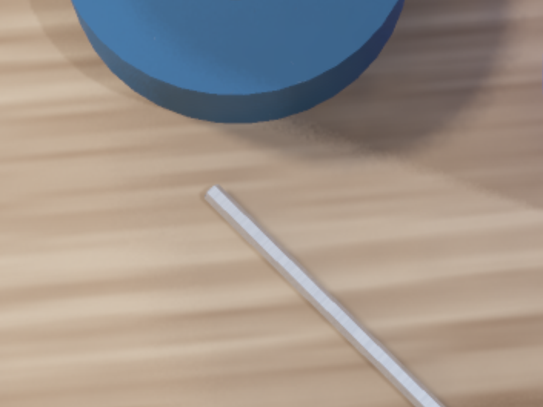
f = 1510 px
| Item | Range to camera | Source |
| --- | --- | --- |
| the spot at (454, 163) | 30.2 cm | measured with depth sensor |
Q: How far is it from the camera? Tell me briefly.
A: Depth: 30.2 cm.
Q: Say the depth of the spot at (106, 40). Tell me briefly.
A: It's 28.9 cm away.
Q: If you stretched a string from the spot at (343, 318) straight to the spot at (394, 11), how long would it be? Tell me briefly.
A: I get 6.1 cm.
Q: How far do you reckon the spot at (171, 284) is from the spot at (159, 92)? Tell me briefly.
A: Straight line: 3.8 cm.
